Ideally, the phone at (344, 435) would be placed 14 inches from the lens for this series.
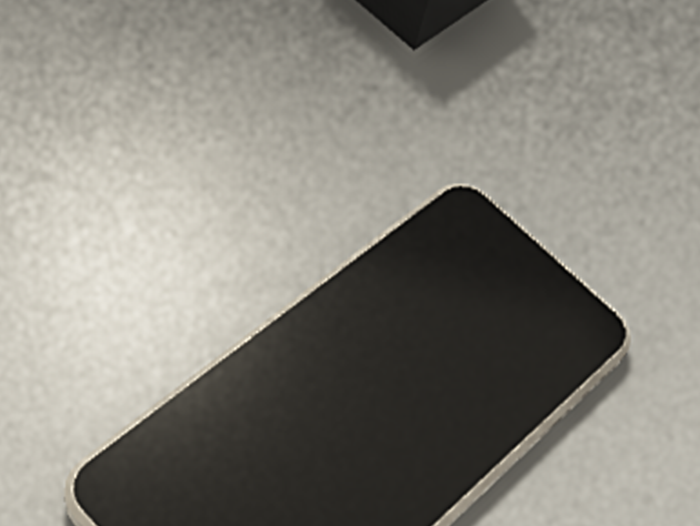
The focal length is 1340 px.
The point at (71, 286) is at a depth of 14.1 inches.
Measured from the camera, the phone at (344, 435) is 13.3 inches away.
